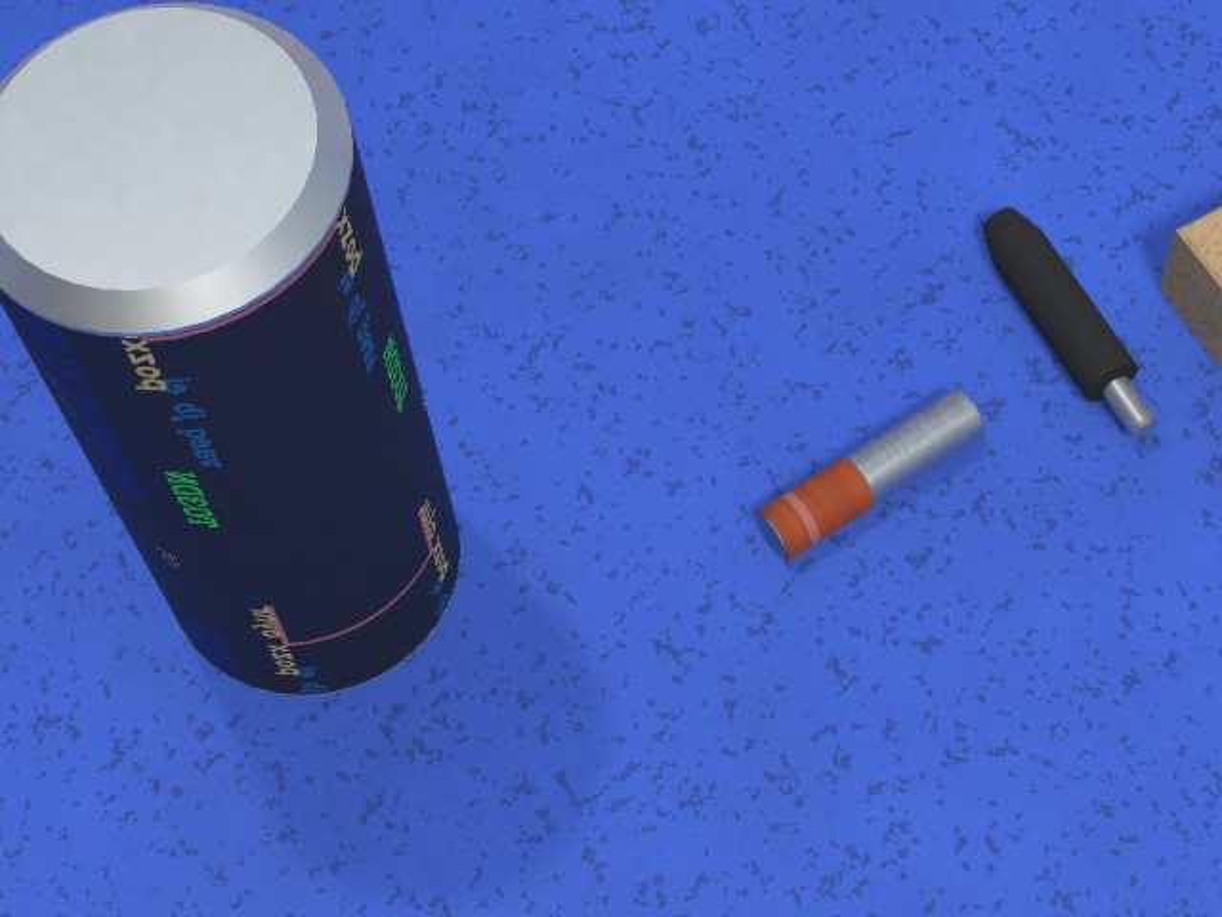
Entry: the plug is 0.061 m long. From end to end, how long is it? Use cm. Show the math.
Physical size = 6.1 cm (from the question)
Answer: 6.1 cm
